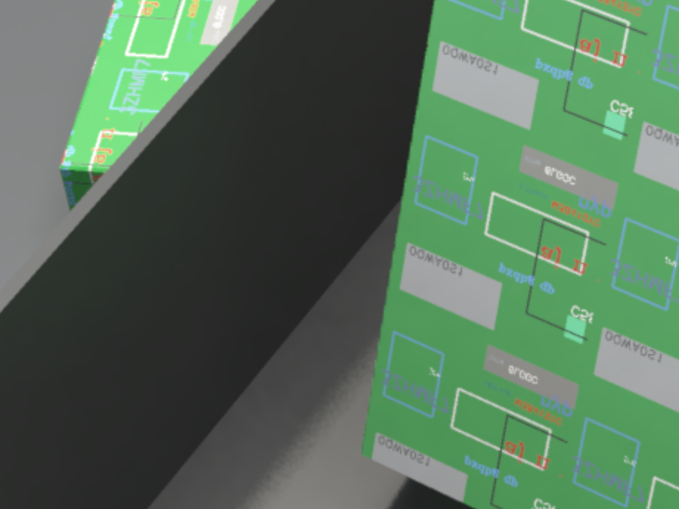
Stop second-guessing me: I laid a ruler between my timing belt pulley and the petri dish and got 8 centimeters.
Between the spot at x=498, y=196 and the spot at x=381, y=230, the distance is 13.6 centimeters.
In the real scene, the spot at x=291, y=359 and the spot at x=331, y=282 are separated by 2.8 centimeters, point to point.
